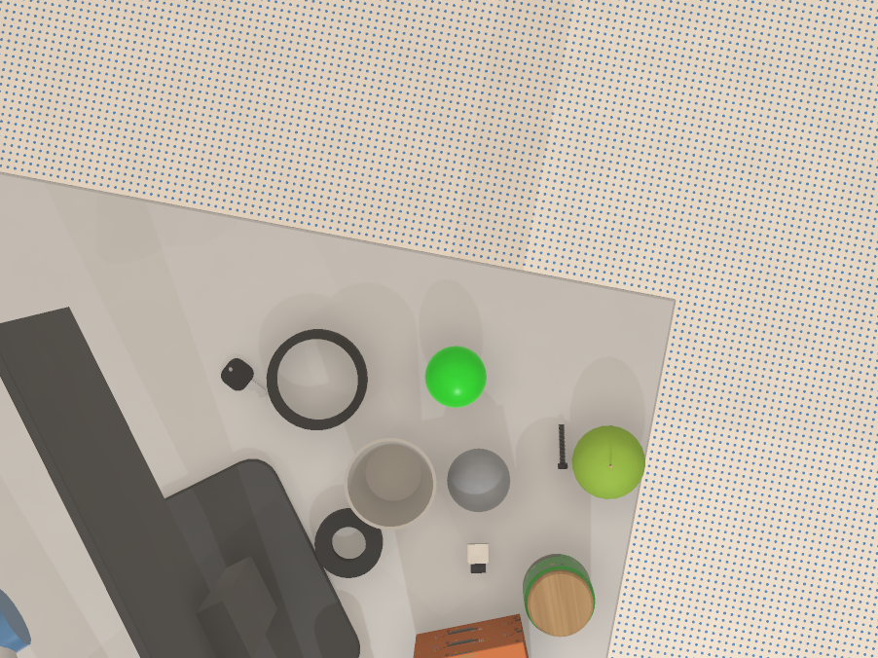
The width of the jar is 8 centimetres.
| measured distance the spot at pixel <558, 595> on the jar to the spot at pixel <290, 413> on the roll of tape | 39 centimetres |
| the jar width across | 8 centimetres |
